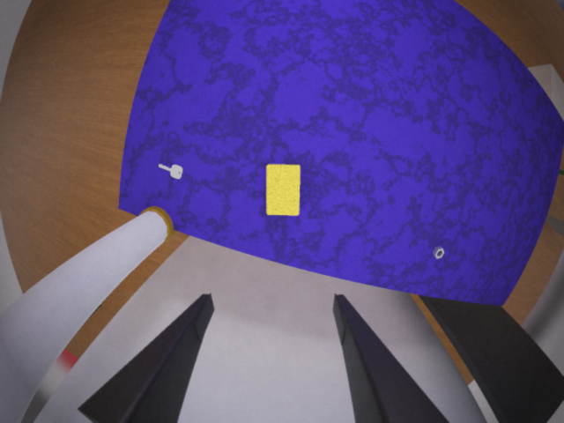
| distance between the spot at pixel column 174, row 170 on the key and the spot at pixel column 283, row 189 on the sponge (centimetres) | 23 |
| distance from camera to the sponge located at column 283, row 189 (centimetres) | 40.3 |
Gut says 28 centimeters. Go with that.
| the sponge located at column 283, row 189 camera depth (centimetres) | 40.3 |
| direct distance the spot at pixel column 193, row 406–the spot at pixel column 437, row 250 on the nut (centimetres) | 69.8 |
